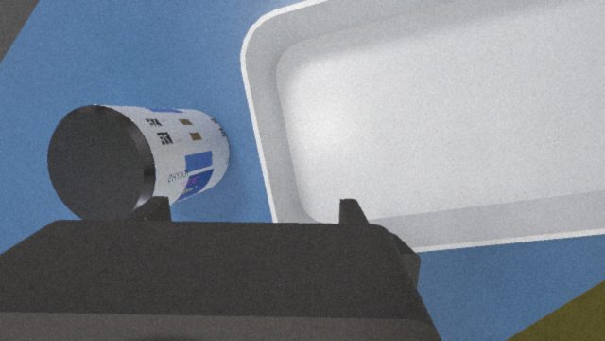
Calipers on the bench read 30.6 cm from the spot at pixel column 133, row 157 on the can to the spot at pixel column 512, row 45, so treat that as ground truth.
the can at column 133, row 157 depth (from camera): 21.2 cm.
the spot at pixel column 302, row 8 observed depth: 22.1 cm.
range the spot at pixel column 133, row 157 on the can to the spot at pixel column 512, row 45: 30.6 cm.
